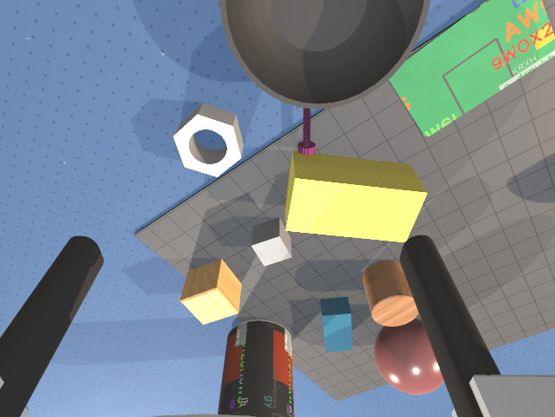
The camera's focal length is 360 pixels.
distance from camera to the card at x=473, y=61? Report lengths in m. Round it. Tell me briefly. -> The depth is 0.22 metres.
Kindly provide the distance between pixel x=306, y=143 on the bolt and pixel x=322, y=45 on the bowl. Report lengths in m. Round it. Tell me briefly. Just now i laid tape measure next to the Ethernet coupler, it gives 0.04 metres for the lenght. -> Just about 0.06 metres.
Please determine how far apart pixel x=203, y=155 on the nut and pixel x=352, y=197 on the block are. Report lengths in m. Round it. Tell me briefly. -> I'd say 0.1 metres.
